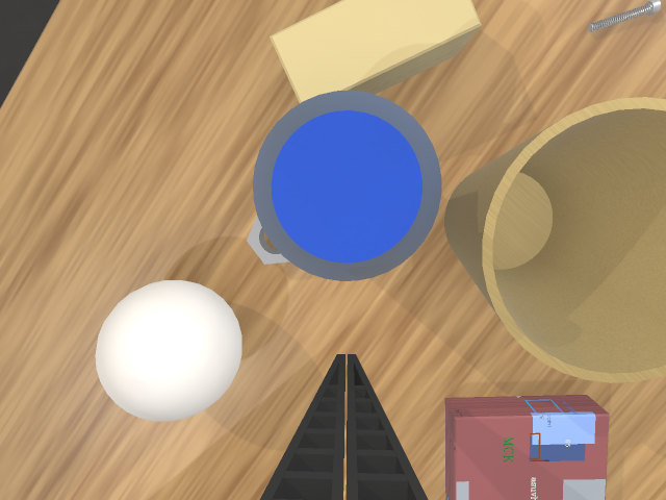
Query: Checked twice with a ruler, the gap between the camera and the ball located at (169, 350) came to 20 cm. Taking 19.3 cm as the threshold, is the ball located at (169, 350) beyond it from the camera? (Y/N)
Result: Y
